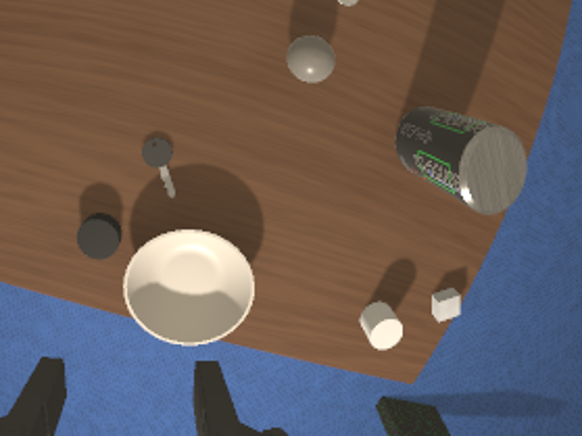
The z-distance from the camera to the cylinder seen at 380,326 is 44 cm.
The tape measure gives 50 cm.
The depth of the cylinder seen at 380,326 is 50 cm.
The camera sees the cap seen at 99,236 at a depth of 42 cm.
